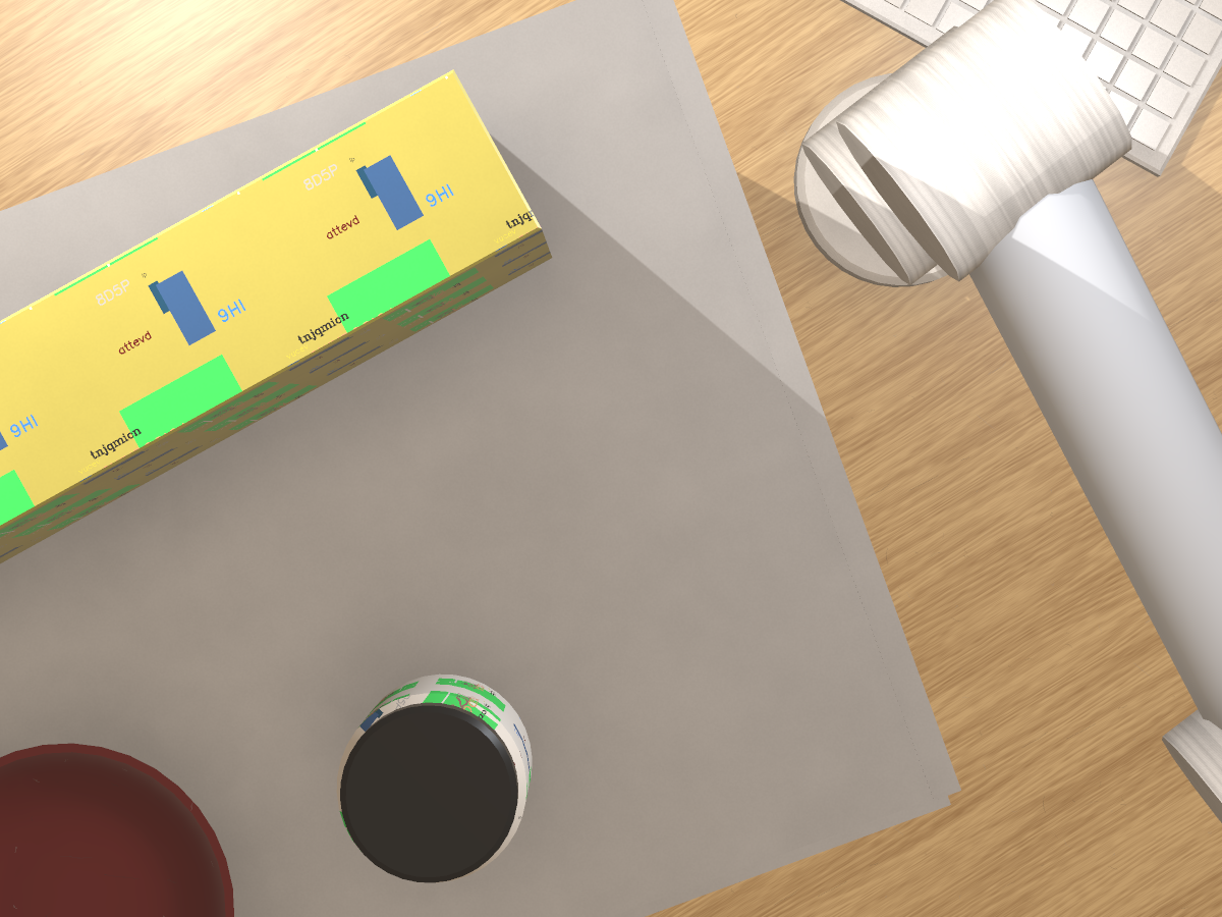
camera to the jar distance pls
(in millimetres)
1099
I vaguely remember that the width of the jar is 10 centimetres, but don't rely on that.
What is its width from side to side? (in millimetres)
62
